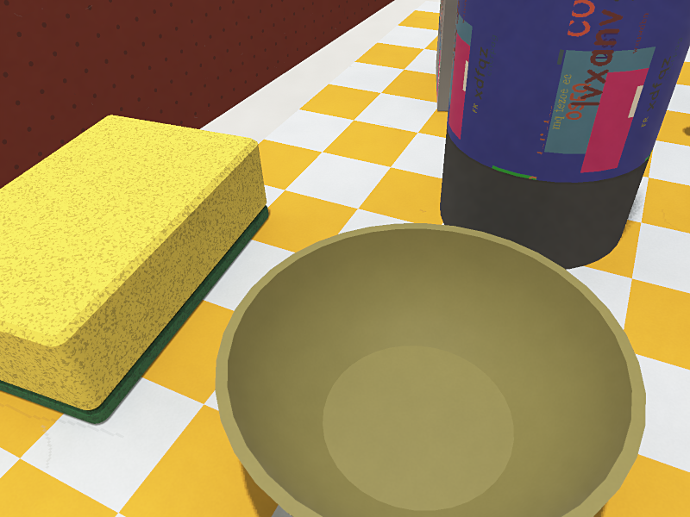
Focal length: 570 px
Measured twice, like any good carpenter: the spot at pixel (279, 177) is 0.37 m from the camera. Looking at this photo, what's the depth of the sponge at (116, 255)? 0.234 m.
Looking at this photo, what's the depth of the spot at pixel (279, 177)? 0.37 m.
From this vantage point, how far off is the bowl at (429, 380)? 0.237 m.
